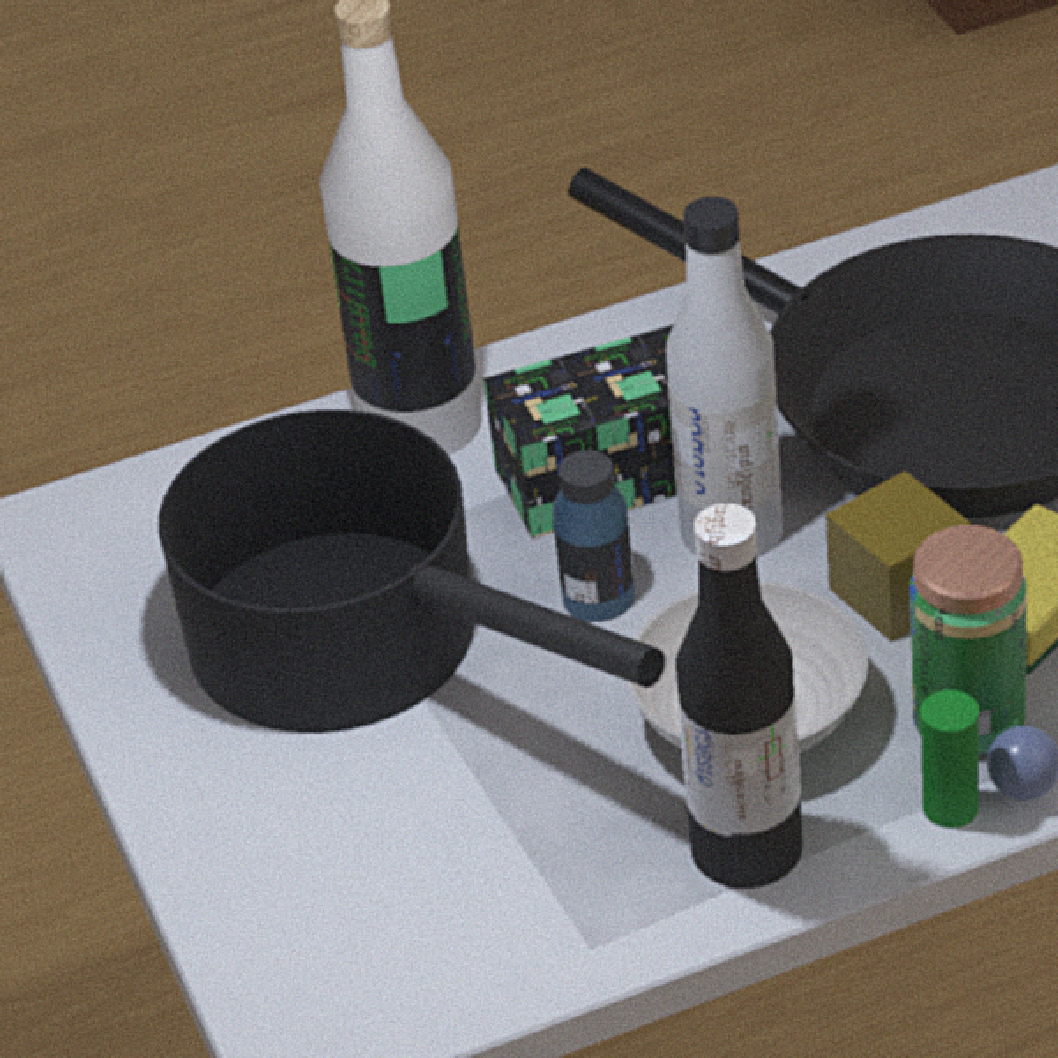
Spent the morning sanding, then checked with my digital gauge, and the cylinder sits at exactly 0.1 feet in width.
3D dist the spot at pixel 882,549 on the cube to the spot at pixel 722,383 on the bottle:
0.4 feet.
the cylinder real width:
0.1 feet.
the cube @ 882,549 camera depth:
7 feet.
